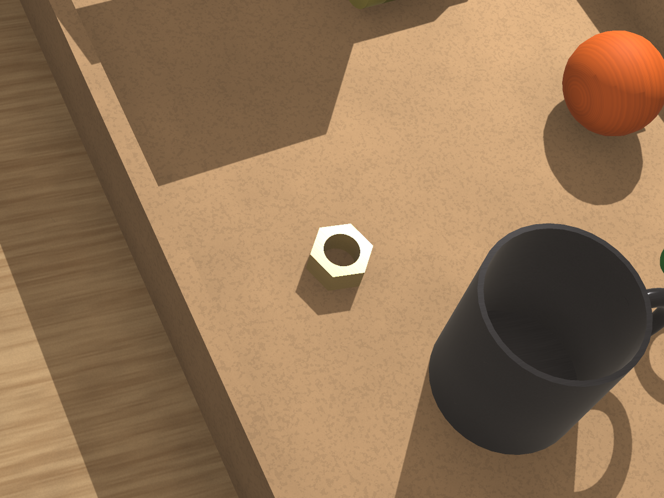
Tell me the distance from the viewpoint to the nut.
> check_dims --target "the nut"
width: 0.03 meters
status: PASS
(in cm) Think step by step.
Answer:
True span = 3.0 cm, as given
Edges: (312, 248), (366, 266)
Span in the image = √((366 - 312)² + (266 - 248)²) = 57 px
Focal length ≈ 1070 px
Distance = focal length · true span / span in the image = 1070 · 3.0 / 57 = 56.3 cm
